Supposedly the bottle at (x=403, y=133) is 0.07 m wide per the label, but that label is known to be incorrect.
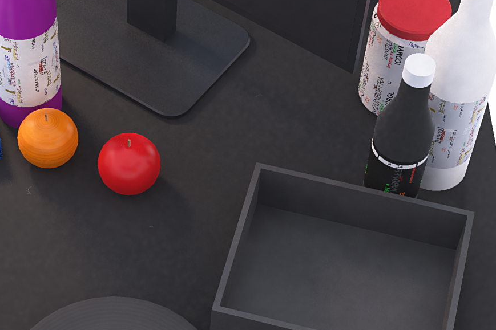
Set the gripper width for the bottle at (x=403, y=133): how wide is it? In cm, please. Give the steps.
Depth ≈ 144.5 cm
Edge pixels: (377, 116), (434, 129)
Apparent size = √((434 − 377)² + (129 − 116)²) = 58 px
Focal length ≈ 1430 px
True size = depth × apparent size ÷ focal length = 144.5 × 58 ÷ 1430 = 5.9 cm
